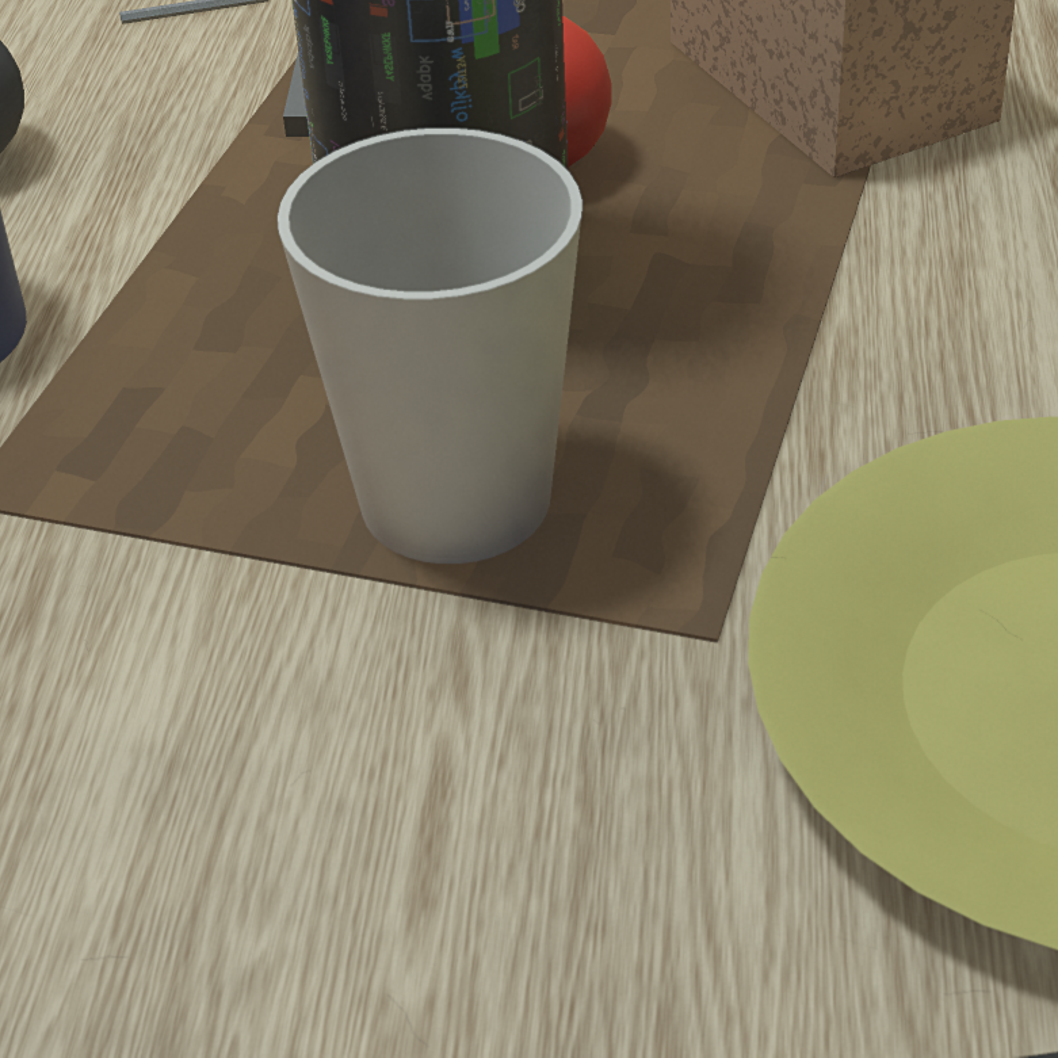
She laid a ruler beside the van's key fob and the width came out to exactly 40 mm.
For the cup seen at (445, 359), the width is 75 mm.
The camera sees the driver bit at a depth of 892 mm.
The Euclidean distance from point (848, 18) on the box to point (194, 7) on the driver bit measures 308 mm.
